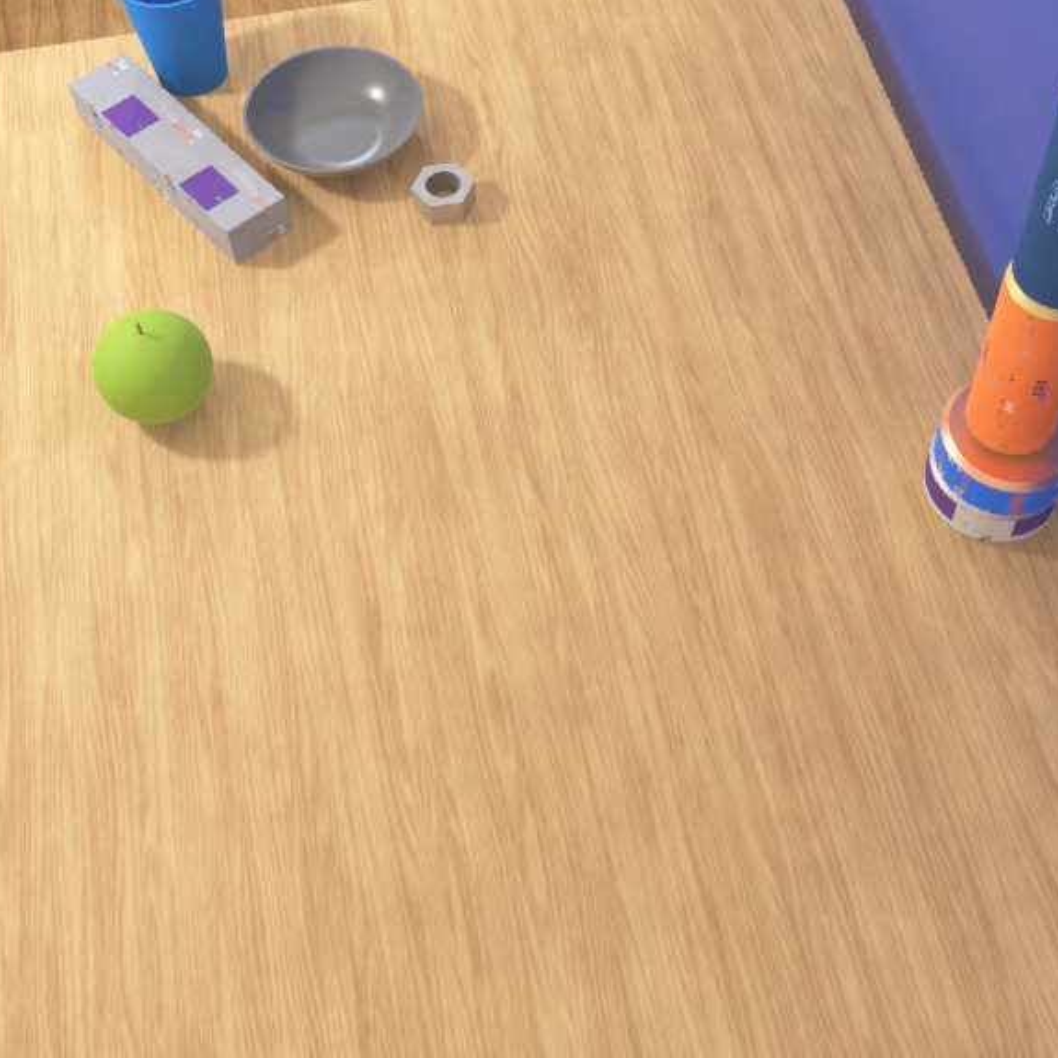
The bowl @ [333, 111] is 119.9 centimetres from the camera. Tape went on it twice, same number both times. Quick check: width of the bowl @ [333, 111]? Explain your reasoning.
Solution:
Depth ≈ 119.9 cm (from the question)
Endpoints: (243, 111), (422, 111)
Size in pixels = 422 - 243 = 179 px
Focal length ≈ 1660 px
True size = depth * size in pixels / focal length = 119.9 * 179 / 1660 = 12.9 cm
